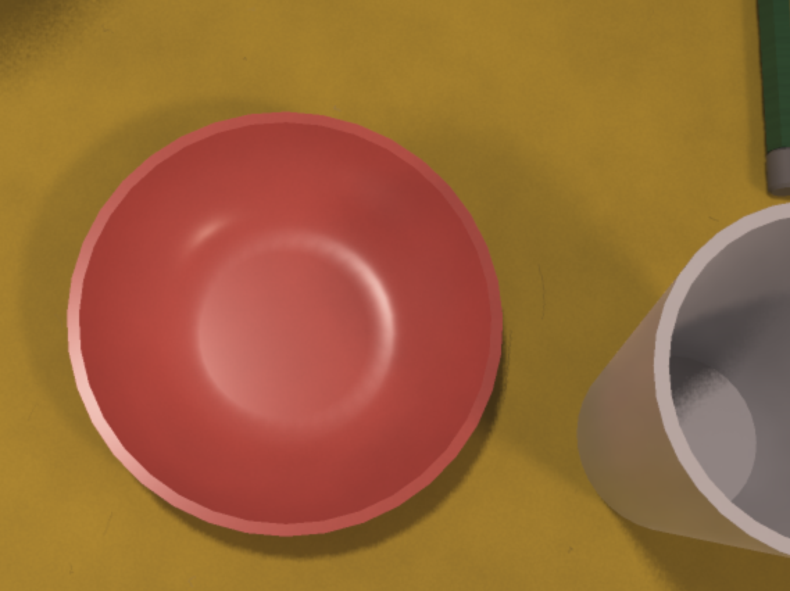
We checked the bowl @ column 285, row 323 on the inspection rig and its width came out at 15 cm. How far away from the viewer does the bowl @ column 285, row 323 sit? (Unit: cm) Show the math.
Actual size = 15.0 cm (your figure)
Endpoints: (68, 324), (501, 324)
Size in the image = 501 - 68 = 433 px
Focal length ≈ 1150 px
Depth = focal length · actual size / size in the image = 1150 · 15.0 / 433 = 39.8 cm
